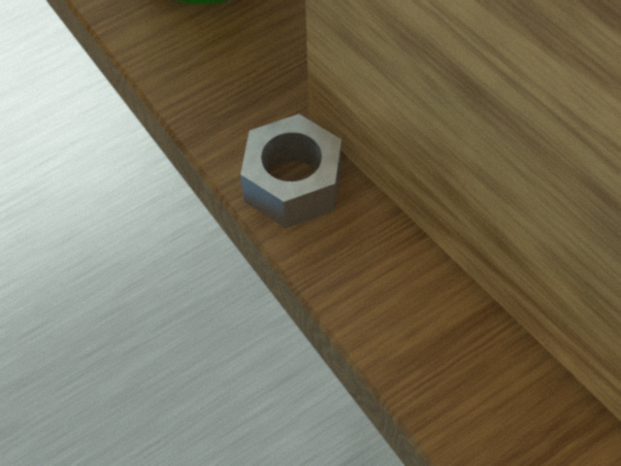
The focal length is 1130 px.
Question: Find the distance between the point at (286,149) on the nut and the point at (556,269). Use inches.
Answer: 5.4 in

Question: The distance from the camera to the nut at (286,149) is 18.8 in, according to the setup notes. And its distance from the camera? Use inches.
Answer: 18.8 in

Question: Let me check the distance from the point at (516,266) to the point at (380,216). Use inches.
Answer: 2.9 in

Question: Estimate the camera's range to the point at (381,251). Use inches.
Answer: 18.1 in

